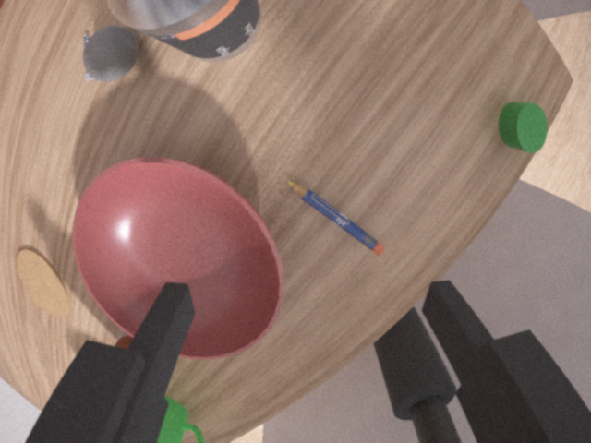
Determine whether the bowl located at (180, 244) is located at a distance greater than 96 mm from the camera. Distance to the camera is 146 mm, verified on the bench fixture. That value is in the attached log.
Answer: Yep.
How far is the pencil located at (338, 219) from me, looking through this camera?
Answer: ~138 mm.
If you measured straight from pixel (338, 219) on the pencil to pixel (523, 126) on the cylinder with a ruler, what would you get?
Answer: ~116 mm.
